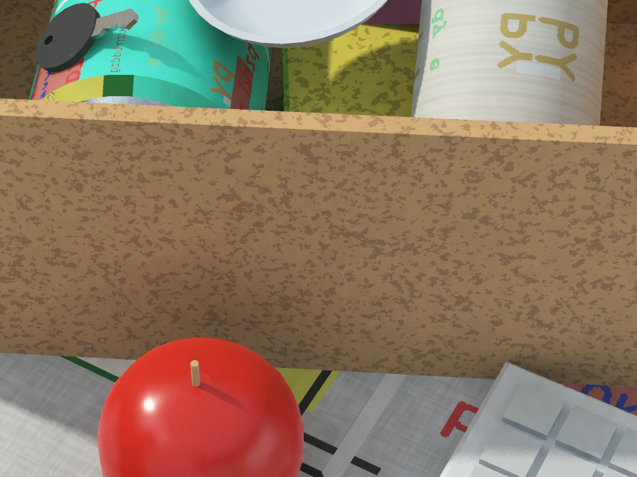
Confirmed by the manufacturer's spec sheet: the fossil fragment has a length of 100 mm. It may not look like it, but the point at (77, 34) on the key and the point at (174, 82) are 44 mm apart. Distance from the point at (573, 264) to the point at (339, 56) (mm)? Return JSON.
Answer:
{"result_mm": 156}
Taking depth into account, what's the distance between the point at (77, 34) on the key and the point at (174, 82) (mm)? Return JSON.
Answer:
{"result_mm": 44}
